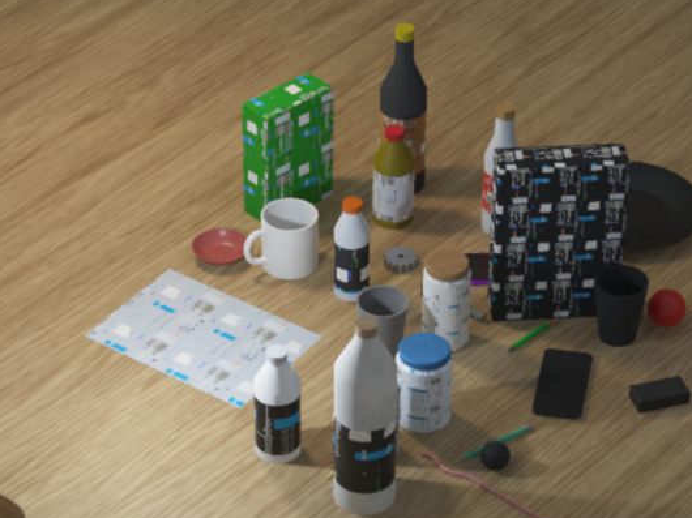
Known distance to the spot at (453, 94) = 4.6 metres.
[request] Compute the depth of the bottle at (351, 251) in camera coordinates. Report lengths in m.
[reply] 4.11 metres.
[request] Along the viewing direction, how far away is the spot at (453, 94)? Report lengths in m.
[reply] 4.6 metres.
